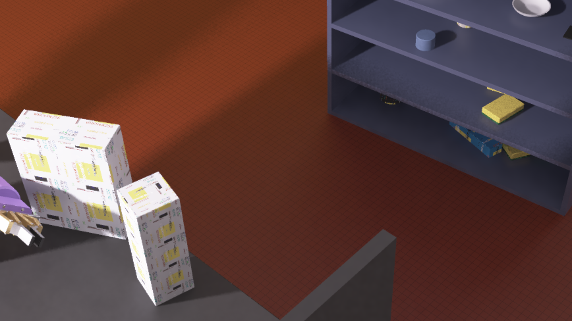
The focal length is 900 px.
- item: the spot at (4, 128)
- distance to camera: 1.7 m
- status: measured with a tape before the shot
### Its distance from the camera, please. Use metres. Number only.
1.7

